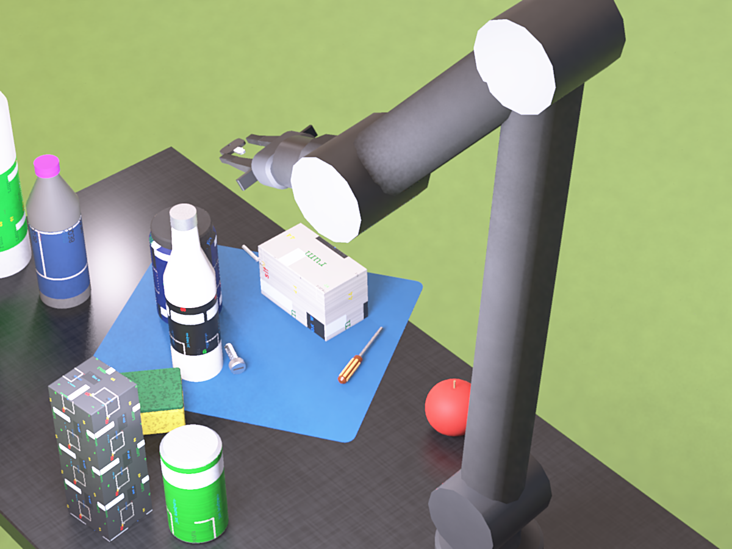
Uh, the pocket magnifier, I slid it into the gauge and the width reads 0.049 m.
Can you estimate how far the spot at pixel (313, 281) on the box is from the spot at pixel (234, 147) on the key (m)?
0.34 m
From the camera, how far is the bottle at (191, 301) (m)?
2.35 m
